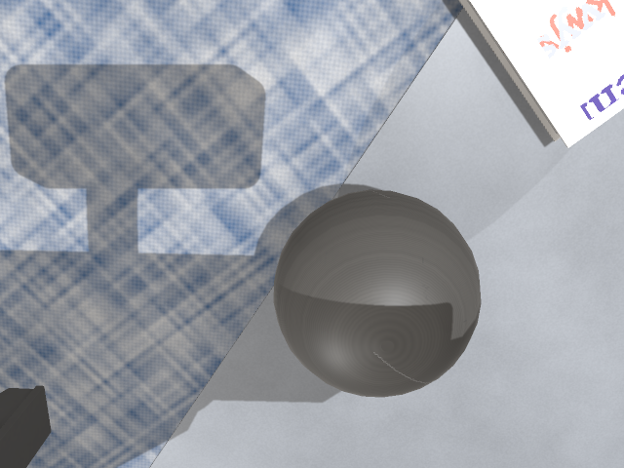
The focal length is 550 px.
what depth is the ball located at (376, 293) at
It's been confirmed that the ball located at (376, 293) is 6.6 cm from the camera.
6.6 cm

